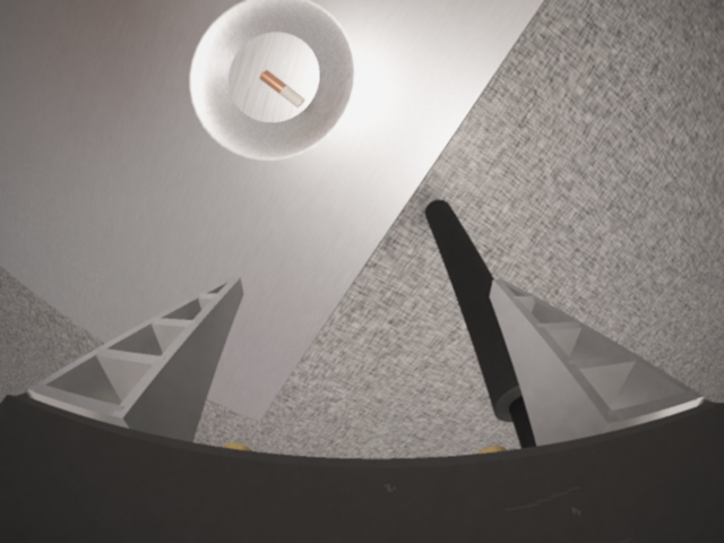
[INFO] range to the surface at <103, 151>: 29.8 centimetres
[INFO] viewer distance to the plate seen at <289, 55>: 25.8 centimetres
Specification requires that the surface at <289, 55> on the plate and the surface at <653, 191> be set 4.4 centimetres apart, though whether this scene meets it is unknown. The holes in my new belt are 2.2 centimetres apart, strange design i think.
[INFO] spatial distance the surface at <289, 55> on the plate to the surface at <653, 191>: 143.7 centimetres
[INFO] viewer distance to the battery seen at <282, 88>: 26.3 centimetres
